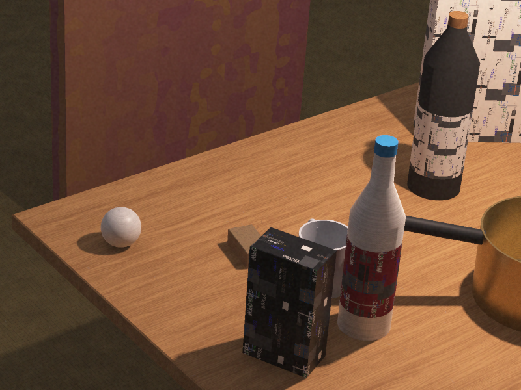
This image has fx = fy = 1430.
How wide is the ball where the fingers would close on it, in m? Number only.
0.06

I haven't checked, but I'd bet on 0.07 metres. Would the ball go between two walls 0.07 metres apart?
yes

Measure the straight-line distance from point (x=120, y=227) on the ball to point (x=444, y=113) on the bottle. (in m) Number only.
0.54

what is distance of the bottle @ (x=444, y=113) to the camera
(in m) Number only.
2.25

